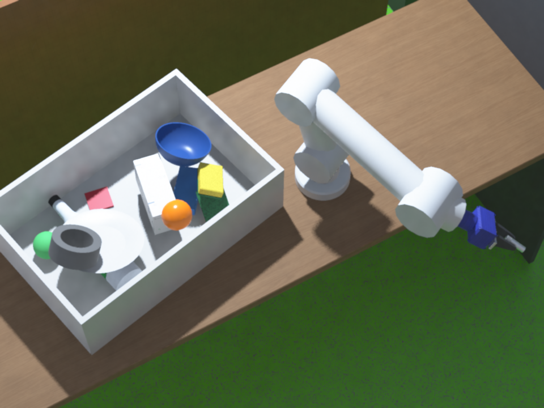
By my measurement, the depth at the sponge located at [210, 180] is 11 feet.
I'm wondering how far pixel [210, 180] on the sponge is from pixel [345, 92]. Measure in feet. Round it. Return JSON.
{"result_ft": 2}
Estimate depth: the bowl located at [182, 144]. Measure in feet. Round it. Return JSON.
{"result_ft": 11}
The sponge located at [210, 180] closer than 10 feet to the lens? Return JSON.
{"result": false}
